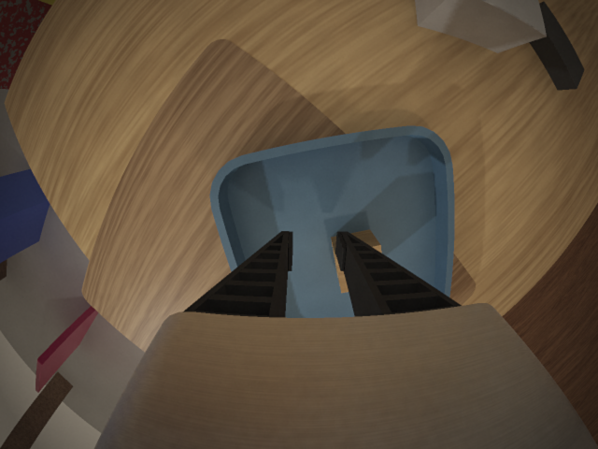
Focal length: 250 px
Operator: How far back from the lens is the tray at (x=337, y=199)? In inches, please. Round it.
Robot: Approx. 7in.
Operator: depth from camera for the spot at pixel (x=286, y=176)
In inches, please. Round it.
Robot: Approx. 7in.
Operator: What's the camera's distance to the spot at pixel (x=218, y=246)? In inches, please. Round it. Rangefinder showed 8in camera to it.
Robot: 8in.
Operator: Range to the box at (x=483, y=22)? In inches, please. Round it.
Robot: Approx. 4in.
